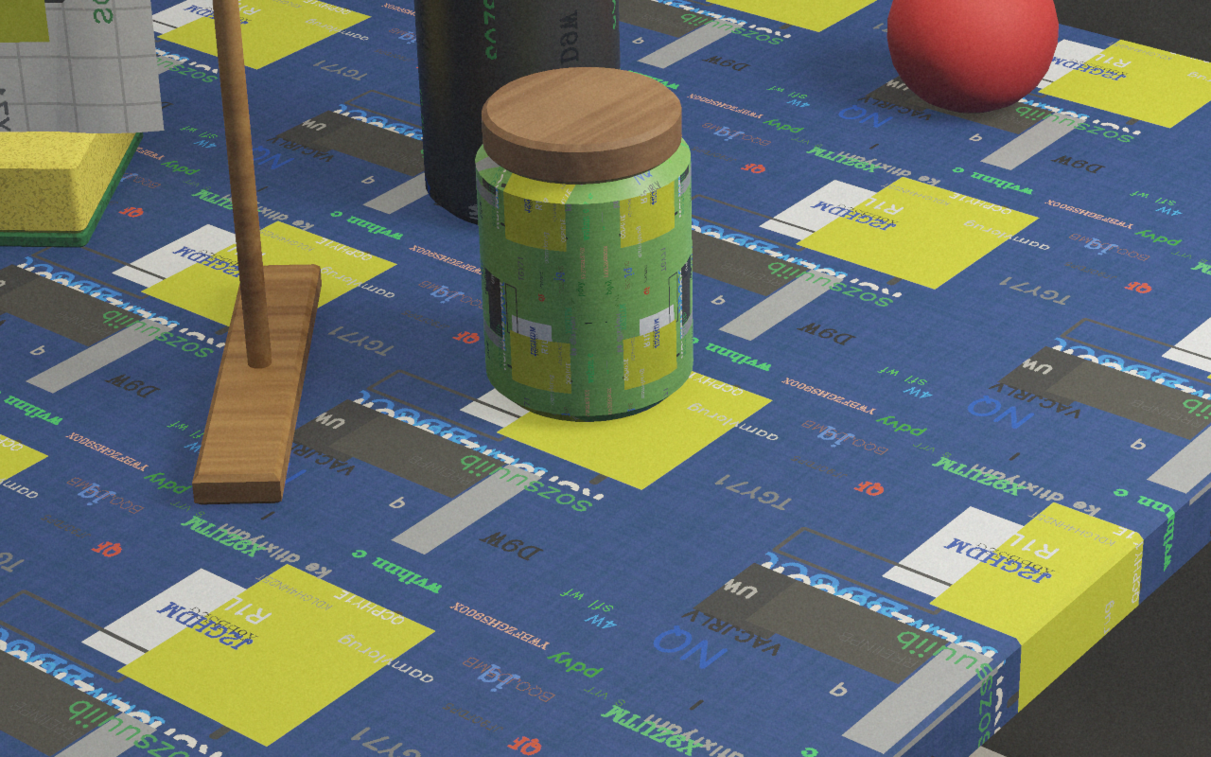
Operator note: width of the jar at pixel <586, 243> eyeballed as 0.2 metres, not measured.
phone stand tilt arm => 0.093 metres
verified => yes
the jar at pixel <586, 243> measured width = 0.07 metres
